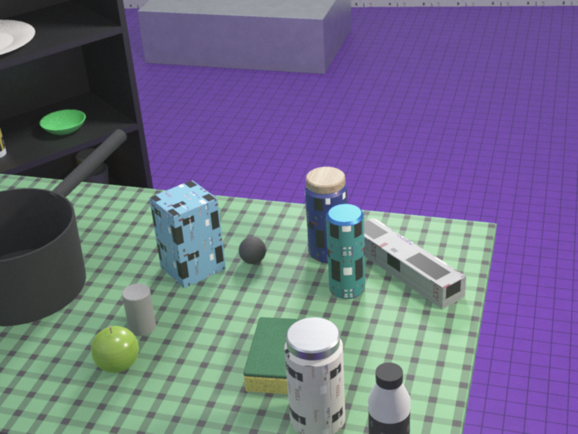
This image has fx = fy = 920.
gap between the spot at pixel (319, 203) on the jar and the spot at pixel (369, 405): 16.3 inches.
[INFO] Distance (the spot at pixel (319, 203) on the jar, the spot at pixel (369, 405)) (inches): 16.3
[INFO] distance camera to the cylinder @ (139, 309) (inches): 51.1
